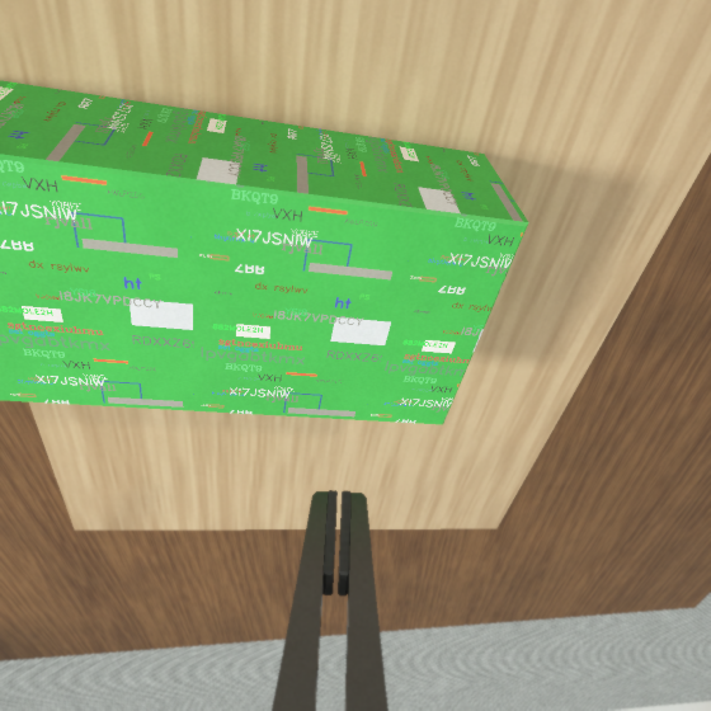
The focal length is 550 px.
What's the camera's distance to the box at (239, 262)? 13.6 cm
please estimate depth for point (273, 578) 34 cm
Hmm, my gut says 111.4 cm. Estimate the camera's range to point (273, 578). 34 cm
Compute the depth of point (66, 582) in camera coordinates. 32.2 cm
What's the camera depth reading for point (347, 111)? 15.7 cm
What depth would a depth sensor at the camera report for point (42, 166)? 11.6 cm
